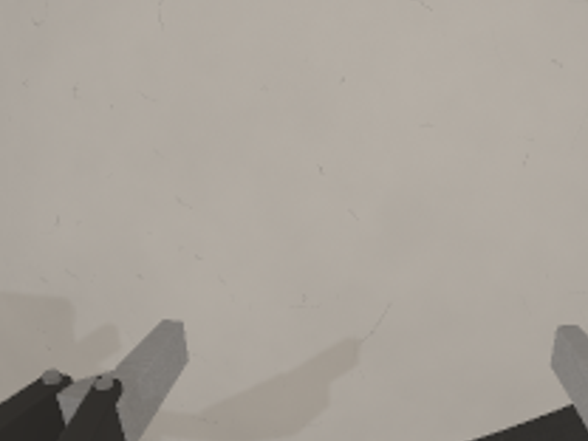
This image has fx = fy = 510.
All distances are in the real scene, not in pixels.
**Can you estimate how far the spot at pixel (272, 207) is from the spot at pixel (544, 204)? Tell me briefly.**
Roughly 116 millimetres in a straight line.

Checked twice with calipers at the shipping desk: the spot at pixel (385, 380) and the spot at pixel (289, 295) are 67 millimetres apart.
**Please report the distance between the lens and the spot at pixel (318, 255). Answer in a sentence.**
It's 234 millimetres away.

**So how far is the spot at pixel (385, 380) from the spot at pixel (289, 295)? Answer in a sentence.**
It comes to 67 millimetres.

